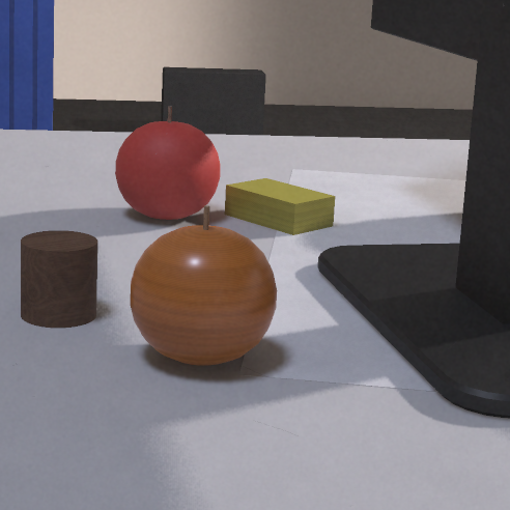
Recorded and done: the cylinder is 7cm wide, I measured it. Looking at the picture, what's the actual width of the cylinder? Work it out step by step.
Physical size ≈ 7.0 cm (as stated)
Answer: 7.0 cm
